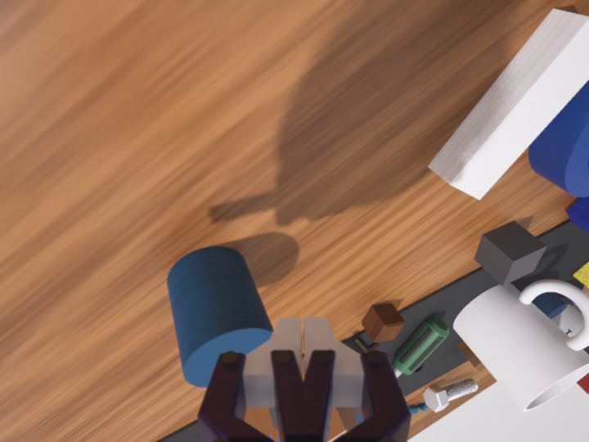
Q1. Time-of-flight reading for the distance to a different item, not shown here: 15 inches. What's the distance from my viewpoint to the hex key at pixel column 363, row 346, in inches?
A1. The camera sees the hex key at pixel column 363, row 346 at a depth of 10.8 inches.

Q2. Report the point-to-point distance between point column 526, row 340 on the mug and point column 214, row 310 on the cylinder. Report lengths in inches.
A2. Measured in 3D, the distance from point column 526, row 340 on the mug to point column 214, row 310 on the cylinder is 10.3 inches.

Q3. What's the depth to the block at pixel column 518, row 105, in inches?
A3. The scene depth at the block at pixel column 518, row 105 is 6.2 inches.

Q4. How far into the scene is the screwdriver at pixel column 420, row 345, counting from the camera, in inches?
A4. The z-distance from the camera to the screwdriver at pixel column 420, row 345 is 11.6 inches.

